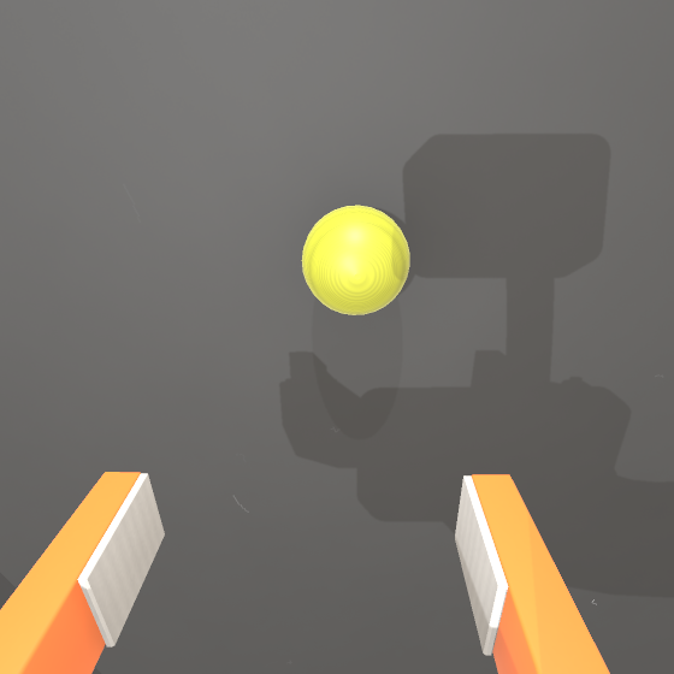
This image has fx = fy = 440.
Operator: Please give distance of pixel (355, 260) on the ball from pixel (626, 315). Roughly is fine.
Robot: 5 inches
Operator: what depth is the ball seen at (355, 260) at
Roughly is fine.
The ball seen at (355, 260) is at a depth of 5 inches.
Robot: 5 inches
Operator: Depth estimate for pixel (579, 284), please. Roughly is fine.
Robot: 7 inches
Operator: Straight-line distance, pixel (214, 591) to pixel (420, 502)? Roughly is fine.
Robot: 5 inches
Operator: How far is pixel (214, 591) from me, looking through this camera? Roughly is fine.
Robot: 9 inches
